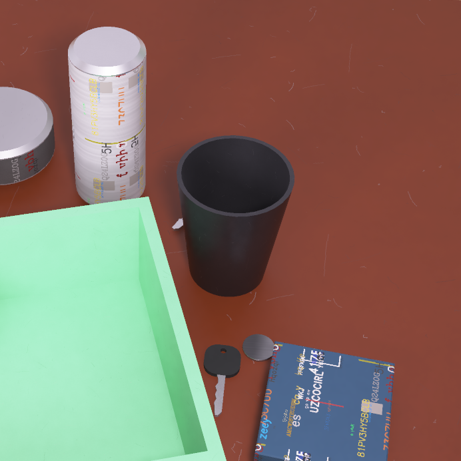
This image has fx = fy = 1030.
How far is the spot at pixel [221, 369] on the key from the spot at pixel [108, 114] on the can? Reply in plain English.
The distance from the spot at pixel [221, 369] on the key to the spot at pixel [108, 114] on the can is 187 mm.
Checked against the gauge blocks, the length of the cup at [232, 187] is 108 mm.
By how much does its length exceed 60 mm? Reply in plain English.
Going by the figure you gave, it's 48 mm.
